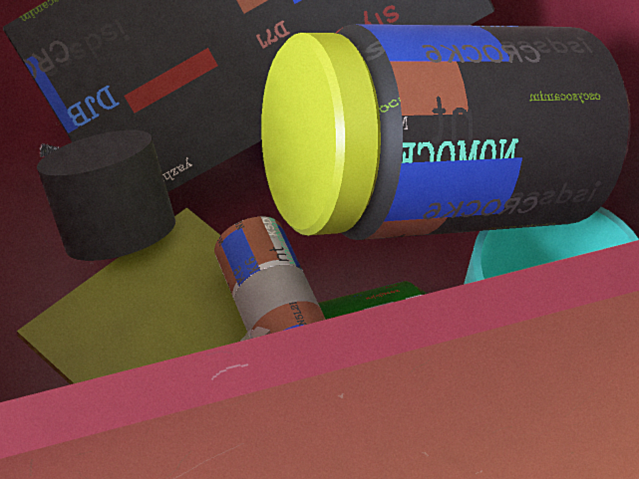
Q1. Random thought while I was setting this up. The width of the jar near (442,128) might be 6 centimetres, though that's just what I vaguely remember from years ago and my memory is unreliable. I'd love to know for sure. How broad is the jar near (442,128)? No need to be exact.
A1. 7 centimetres, roughly.

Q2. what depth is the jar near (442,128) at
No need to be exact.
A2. About 33 centimetres.

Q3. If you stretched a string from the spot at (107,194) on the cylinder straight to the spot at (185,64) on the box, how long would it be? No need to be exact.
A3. approx 10 centimetres

